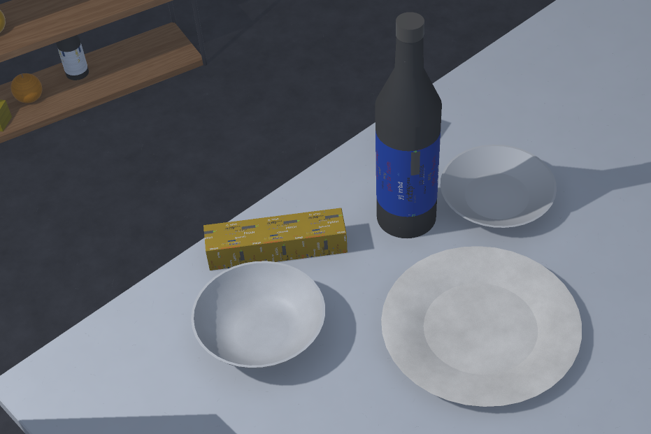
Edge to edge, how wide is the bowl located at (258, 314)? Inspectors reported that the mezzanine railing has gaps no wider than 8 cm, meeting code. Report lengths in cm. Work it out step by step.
Depth ≈ 118.9 cm
Endpoints: (191, 315), (324, 315)
Size in the image = 324 - 191 = 133 px
Focal length ≈ 1040 px
Real size = depth · size in the image / focal length = 118.9 · 133 / 1040 = 15.2 cm
